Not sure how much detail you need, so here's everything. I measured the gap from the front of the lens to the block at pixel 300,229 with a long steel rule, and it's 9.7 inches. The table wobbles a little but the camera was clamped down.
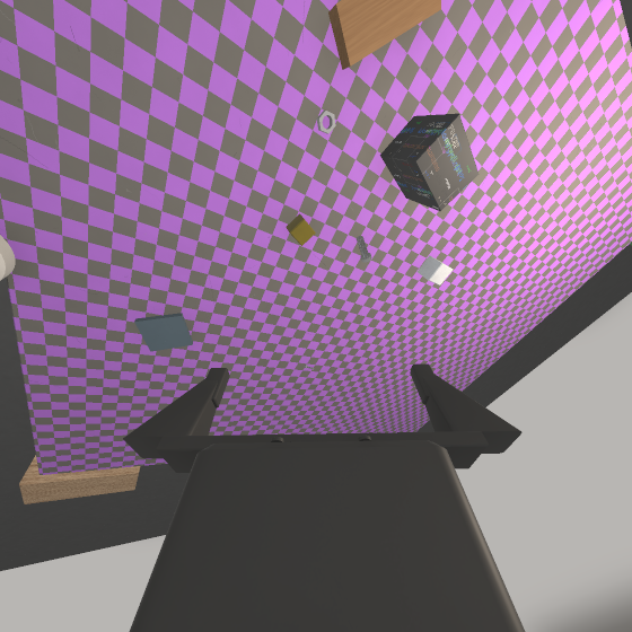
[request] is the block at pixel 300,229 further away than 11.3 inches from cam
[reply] no
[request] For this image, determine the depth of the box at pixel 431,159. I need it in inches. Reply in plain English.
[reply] It's 8 inches away.
